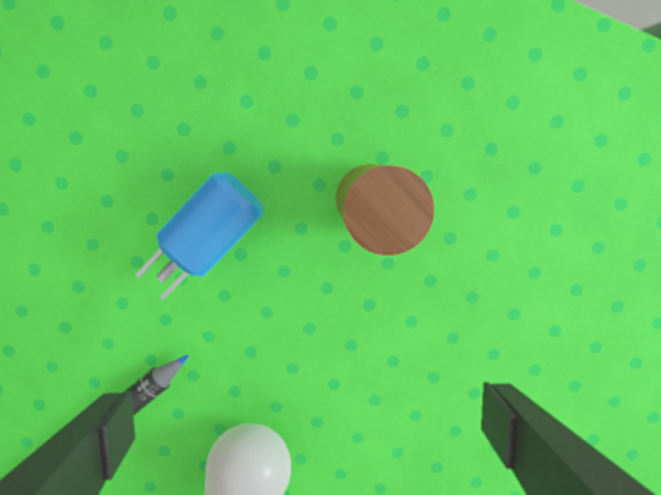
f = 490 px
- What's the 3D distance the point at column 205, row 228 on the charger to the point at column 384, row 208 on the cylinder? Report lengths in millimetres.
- 67 millimetres
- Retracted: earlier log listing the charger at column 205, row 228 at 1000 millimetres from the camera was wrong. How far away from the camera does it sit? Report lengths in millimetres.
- 179 millimetres
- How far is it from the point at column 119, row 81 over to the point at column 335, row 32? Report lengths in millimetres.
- 90 millimetres
